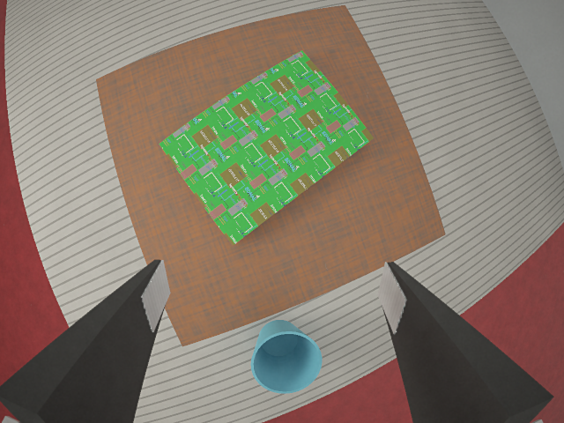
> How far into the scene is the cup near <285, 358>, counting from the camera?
The camera is 38.5 centimeters from the cup near <285, 358>.
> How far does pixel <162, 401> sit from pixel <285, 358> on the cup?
About 20.2 centimeters.
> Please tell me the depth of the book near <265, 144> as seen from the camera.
Close to 38.2 centimeters.
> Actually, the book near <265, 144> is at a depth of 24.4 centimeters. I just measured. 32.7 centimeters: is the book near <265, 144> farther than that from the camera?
No
